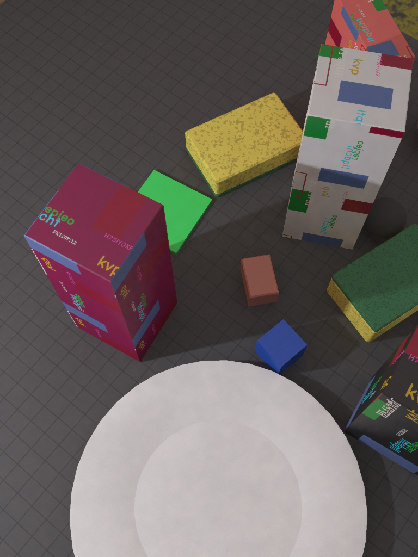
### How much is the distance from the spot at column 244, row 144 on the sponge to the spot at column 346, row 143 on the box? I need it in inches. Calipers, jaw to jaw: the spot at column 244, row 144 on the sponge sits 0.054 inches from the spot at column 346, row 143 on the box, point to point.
0.054 inches can't be right. It looks like about 7.4 inches.

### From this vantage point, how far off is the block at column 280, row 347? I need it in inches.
23.5 inches from the camera.

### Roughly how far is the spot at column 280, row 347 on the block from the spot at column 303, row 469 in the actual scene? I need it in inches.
The distance is about 4.3 inches.

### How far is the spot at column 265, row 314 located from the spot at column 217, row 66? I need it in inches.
Around 12.4 inches, point to point.

